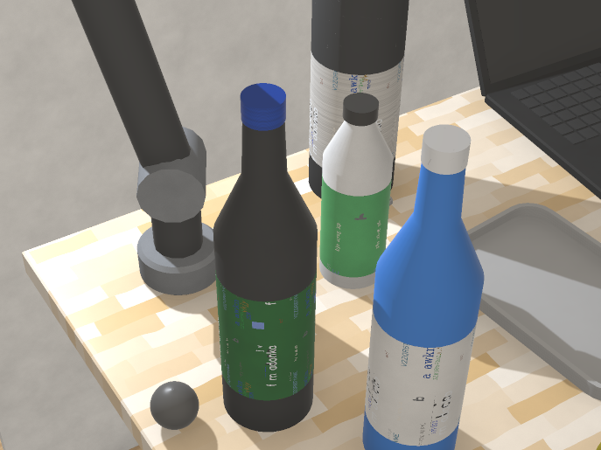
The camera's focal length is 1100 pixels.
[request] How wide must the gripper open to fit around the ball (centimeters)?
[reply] 3.8 cm.
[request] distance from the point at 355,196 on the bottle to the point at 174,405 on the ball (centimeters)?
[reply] 24 cm.
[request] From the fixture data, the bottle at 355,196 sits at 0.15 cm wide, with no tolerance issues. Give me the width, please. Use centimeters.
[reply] Roughly 5.9 cm. The 0.15 cm figure must have the wrong number or unit.
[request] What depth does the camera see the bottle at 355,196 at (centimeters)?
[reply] 95.2 cm.
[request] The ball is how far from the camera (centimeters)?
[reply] 88.1 cm.
